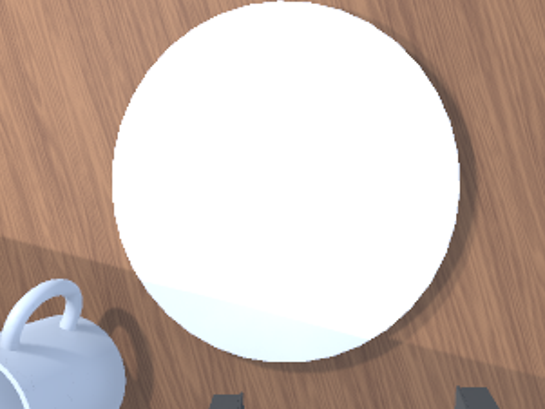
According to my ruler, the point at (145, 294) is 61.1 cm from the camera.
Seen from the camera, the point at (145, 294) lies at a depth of 61.1 cm.
